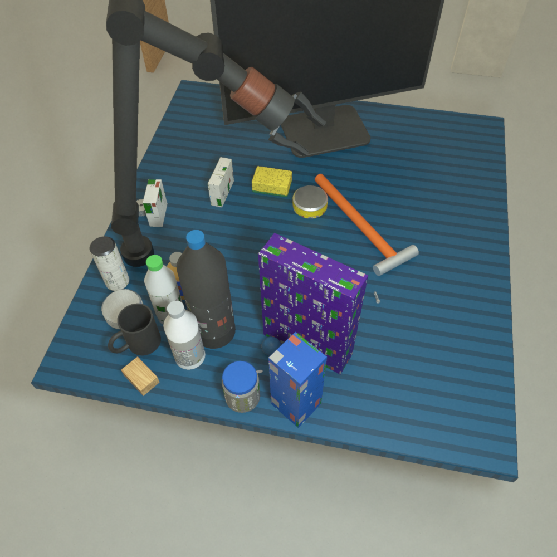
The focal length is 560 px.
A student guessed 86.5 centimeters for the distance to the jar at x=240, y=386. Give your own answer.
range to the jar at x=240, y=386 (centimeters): 101.5
